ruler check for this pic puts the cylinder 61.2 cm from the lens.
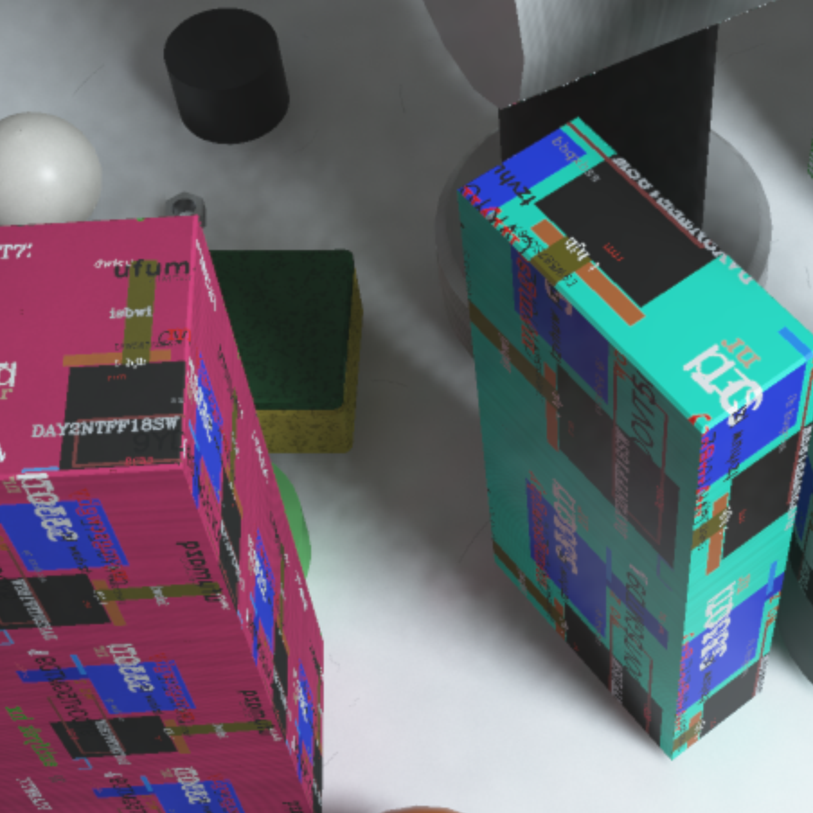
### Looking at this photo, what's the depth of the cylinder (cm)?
61.2 centimeters

